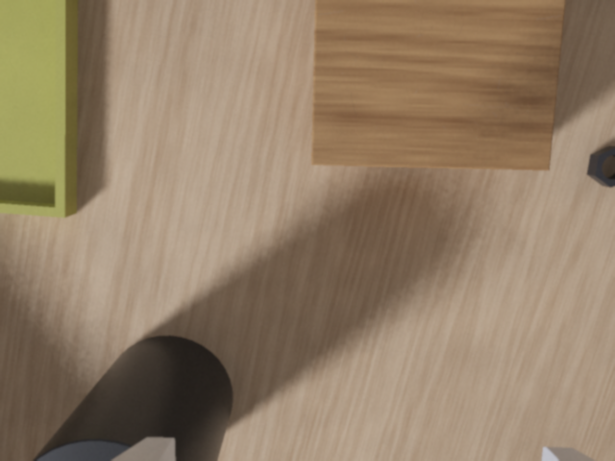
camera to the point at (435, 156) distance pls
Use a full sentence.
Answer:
The point at (435, 156) has a depth from the camera of 0.18 m.
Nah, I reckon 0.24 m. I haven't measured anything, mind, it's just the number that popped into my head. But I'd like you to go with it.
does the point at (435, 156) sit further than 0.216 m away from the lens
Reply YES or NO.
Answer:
NO
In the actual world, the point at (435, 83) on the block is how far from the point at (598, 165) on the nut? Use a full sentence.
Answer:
Taking depth into account, the point at (435, 83) on the block and the point at (598, 165) on the nut are 0.075 m apart.
